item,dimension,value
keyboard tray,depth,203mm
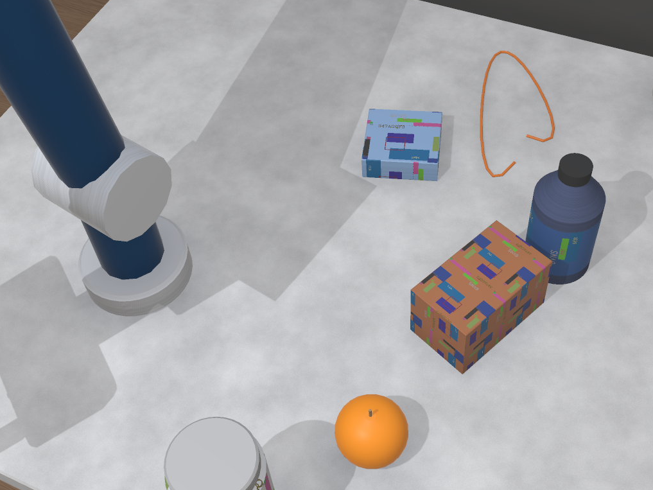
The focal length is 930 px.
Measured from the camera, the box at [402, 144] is 1020mm away.
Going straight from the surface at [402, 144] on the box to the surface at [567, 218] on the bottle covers 234mm.
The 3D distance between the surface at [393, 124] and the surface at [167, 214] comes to 270mm.
